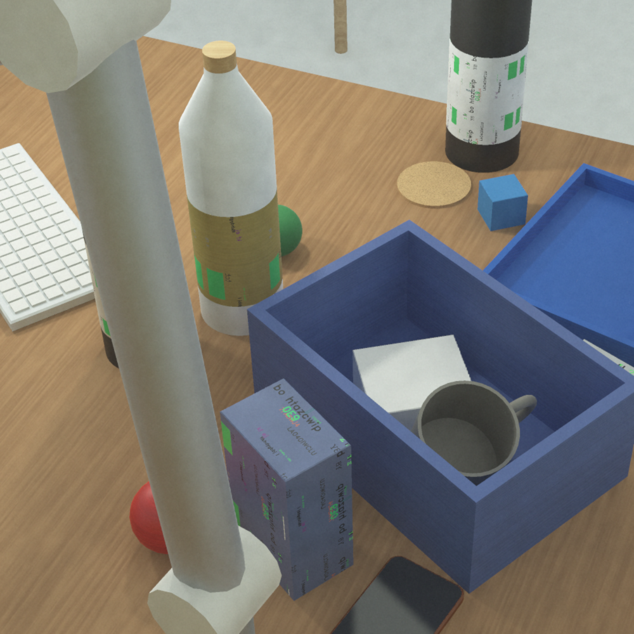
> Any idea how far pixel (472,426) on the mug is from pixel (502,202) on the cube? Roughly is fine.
Approximately 14 inches.
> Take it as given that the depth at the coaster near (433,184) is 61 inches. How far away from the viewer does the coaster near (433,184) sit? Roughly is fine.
I'll go with the given 61 inches.
